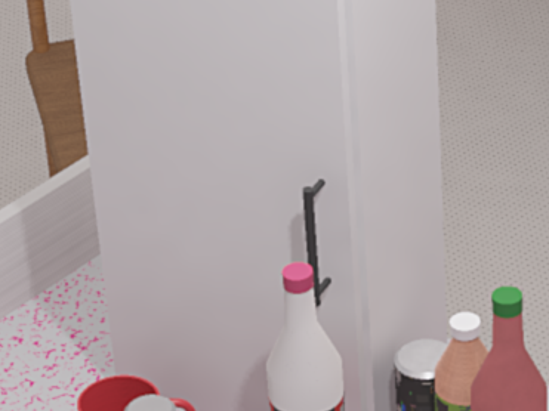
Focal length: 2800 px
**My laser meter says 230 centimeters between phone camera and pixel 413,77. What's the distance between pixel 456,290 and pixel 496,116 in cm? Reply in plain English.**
43 centimeters

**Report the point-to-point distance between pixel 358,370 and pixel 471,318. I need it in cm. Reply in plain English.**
Straight line: 12 centimeters.

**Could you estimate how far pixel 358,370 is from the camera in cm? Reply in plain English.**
It's 235 centimeters away.

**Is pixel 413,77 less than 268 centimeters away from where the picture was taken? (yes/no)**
Yes

